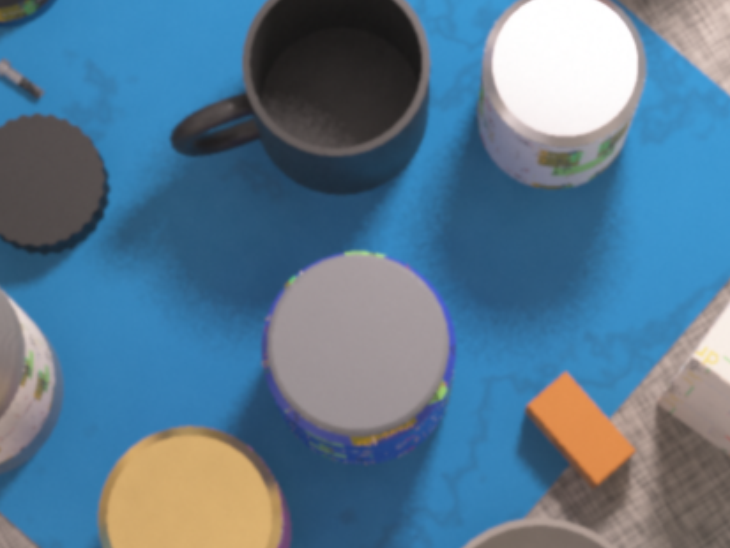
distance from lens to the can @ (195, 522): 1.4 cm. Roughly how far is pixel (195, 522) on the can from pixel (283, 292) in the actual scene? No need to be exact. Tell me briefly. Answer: That's roughly 0.1 meters.
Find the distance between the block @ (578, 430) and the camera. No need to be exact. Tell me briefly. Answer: 1.5 meters.
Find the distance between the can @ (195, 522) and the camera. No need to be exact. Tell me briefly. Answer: That 1.4 cm doesn't fit this picture. I'd estimate 1.4 meters.
